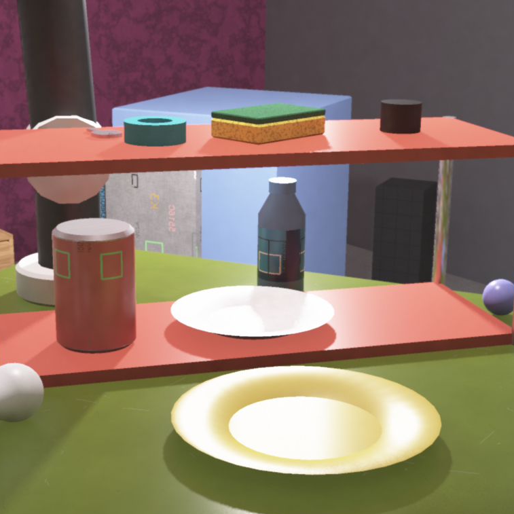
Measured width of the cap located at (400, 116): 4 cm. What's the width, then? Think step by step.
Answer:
True size = 4.0 cm (your figure)
There's nothing to calculate: the width is 4.0 cm.
